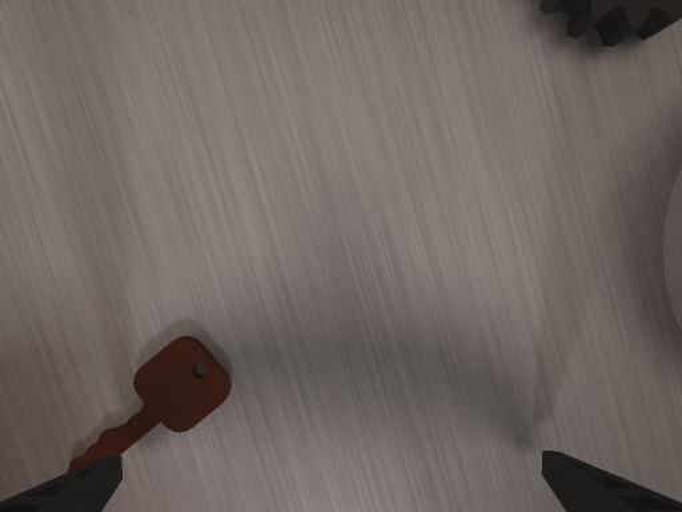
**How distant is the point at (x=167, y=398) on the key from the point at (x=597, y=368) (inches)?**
4.6in.

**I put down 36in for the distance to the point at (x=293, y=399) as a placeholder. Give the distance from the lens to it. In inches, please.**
4.9in.

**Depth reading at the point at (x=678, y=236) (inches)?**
4.6in.

